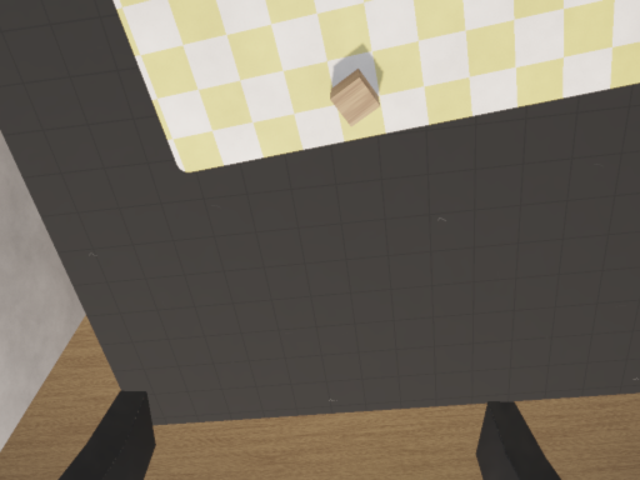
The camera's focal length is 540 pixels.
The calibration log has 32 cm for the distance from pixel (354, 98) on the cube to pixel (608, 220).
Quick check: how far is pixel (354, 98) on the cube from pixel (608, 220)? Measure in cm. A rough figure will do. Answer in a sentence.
It comes to 32 cm.
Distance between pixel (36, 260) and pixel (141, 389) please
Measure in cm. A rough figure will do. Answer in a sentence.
I get 36 cm.
